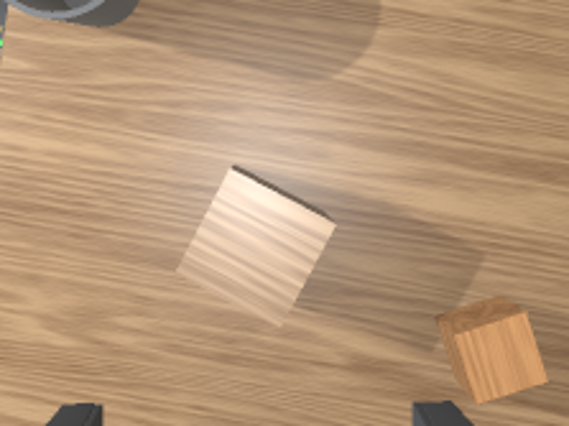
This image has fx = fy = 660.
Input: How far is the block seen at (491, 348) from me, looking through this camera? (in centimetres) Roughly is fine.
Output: 35
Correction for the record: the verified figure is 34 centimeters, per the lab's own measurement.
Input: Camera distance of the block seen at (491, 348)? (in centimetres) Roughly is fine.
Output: 34
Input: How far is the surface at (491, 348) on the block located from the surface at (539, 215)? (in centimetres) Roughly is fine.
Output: 8
